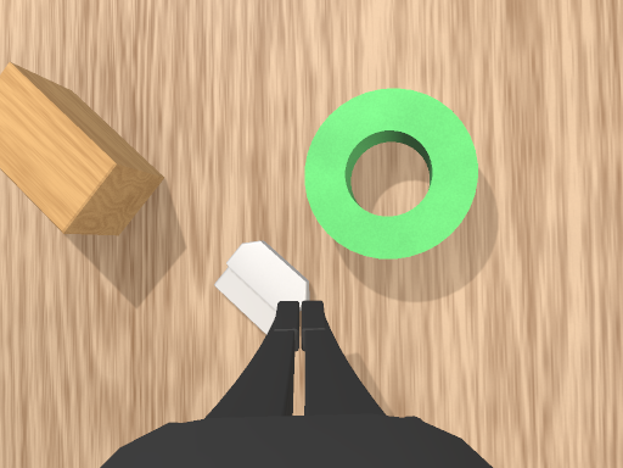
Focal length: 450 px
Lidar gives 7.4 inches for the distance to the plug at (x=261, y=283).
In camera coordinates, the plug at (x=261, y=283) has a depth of 7.4 inches.
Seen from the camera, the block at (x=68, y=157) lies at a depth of 6.9 inches.
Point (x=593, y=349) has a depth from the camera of 6.7 inches.
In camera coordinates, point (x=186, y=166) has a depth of 8.1 inches.
